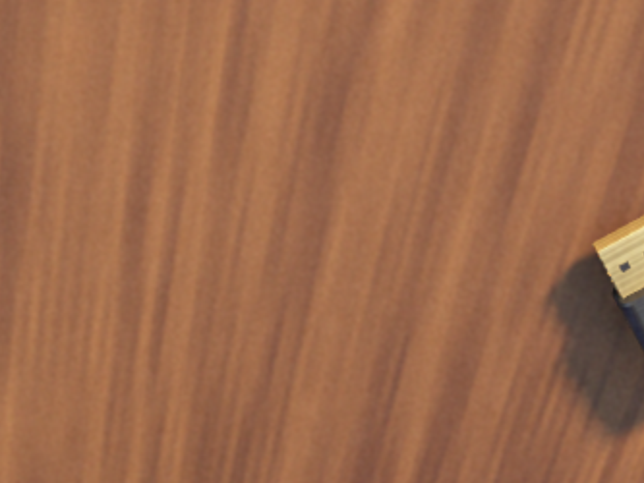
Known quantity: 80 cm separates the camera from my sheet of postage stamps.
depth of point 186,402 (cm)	22.2
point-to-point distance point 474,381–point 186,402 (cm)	6.1
